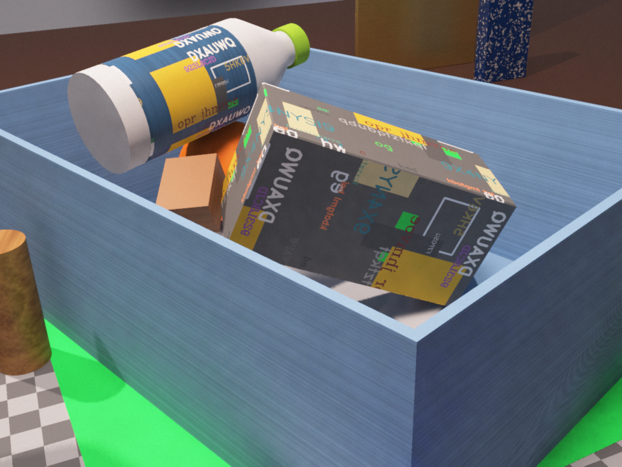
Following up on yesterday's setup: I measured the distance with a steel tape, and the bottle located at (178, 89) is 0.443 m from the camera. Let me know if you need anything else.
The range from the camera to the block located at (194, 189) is 0.402 m.
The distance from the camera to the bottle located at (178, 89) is 0.443 m.
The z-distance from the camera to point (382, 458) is 0.255 m.
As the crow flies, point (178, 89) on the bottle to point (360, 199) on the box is 0.144 m.
